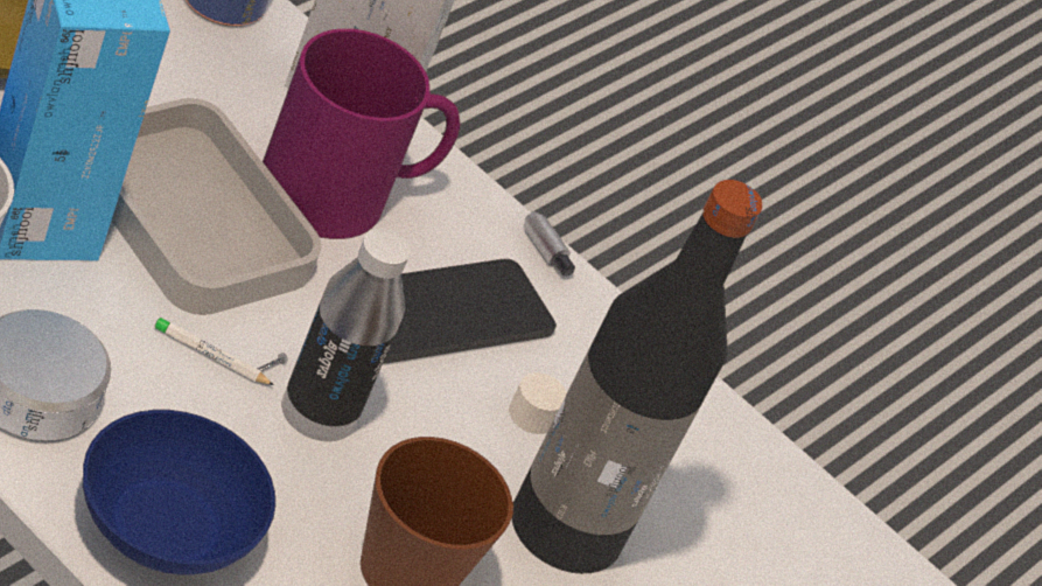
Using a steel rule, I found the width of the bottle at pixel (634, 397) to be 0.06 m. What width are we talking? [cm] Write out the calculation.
Physical size: about 6.0 cm (from the question)
Answer: 6.0 cm
